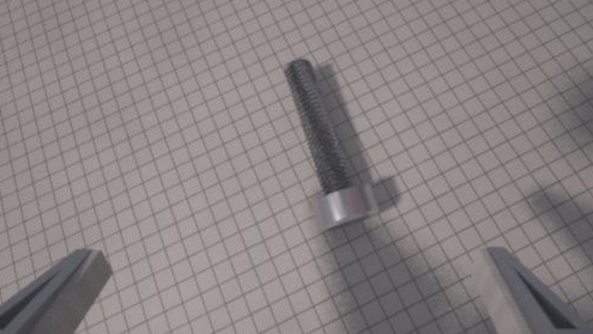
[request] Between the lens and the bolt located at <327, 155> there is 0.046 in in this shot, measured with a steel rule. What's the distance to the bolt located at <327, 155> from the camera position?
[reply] About 6.2 in, going by the photo. Is 0.046 in a typo?
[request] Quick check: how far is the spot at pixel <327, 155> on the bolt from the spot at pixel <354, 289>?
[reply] about 2.7 in
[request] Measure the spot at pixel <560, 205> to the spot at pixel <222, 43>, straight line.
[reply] about 8.3 in
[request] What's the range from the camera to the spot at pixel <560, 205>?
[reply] about 6.1 in
